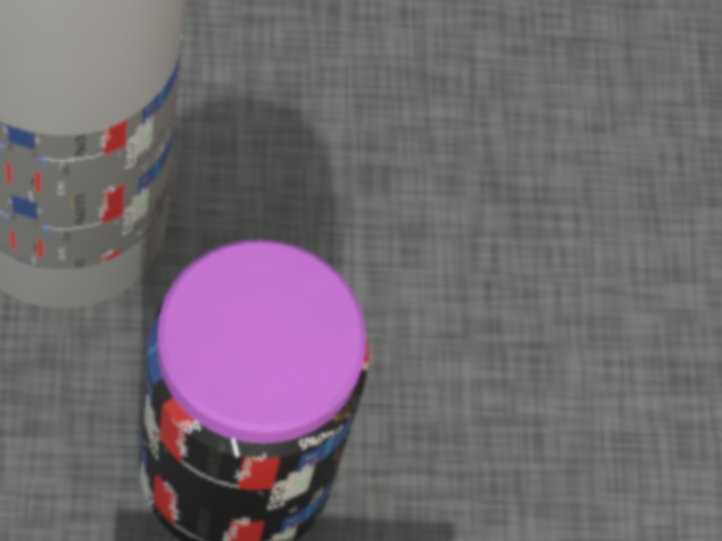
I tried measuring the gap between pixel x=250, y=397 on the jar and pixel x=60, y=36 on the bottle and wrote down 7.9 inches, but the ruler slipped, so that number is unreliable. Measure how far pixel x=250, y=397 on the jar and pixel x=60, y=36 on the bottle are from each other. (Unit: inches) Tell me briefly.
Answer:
roughly 5.5 inches
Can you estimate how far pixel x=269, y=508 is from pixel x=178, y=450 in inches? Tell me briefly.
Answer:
roughly 2 inches
